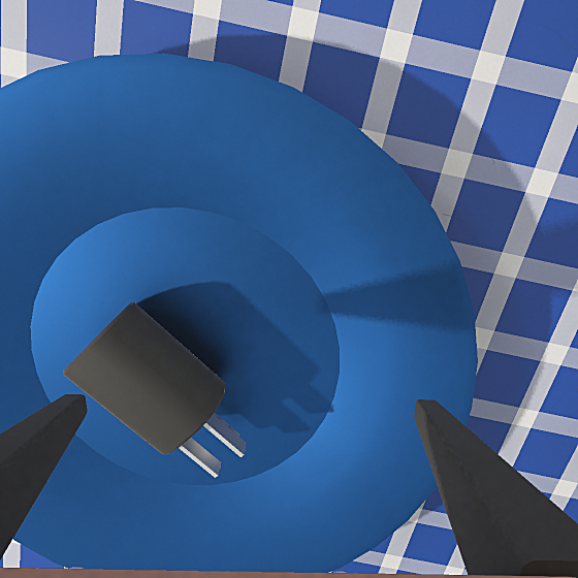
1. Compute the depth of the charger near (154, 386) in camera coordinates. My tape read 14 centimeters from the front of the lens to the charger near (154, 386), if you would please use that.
14 centimeters
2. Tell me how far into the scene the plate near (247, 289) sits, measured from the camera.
~15.5 centimeters
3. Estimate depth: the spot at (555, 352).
~16.3 centimeters
